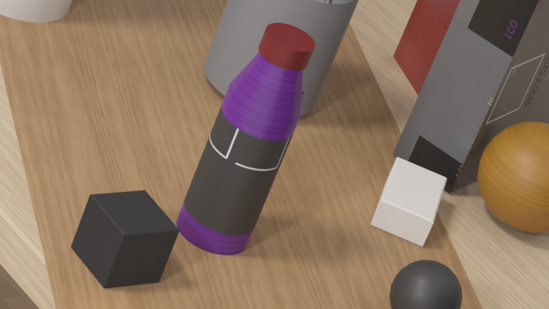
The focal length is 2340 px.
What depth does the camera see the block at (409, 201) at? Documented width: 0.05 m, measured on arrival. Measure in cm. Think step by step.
Actual size ≈ 5.0 cm, as given
Opposite edges: (383, 190), (436, 213)
Apparent size = sqrt((436 - 383)^2 + (213 - 190)^2) = 58 px
Depth = focal length * actual size / apparent size = 2340 * 5.0 / 58 = 201.7 cm
